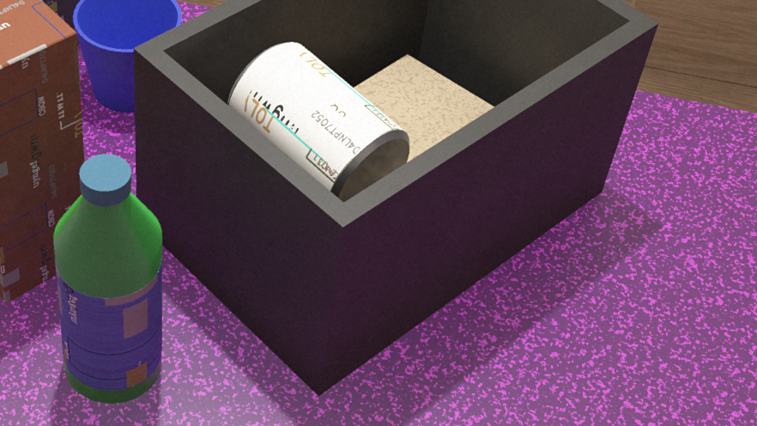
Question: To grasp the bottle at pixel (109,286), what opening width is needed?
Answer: Roughly 64 mm

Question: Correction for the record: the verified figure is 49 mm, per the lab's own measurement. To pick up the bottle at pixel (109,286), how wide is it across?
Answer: 49 mm

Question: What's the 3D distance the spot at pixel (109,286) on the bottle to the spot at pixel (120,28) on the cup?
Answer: Roughly 269 mm

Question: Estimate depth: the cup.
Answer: Roughly 843 mm

